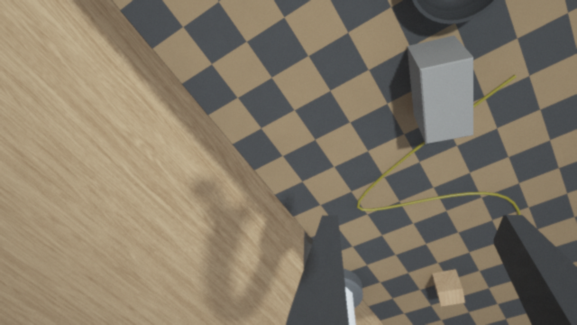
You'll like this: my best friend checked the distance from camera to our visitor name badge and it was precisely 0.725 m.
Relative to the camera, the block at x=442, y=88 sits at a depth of 0.354 m.
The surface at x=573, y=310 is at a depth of 0.086 m.
